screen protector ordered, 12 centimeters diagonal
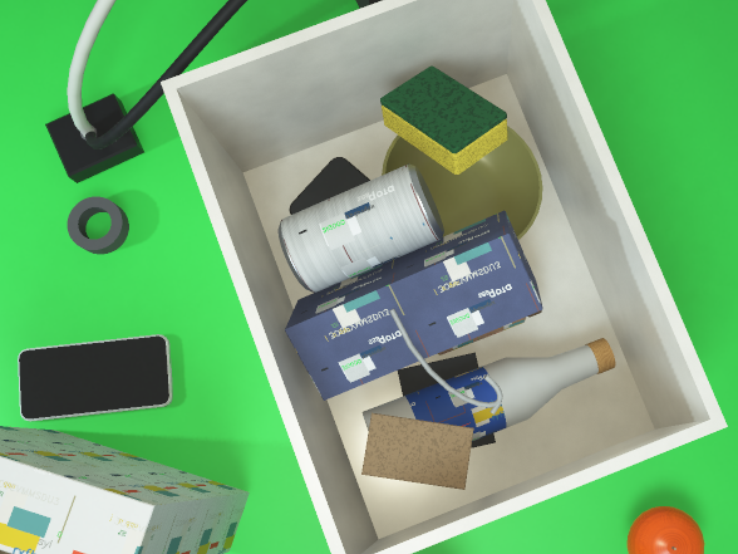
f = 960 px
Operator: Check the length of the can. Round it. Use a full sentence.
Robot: The span of the can along its longest direction is 13 centimeters.
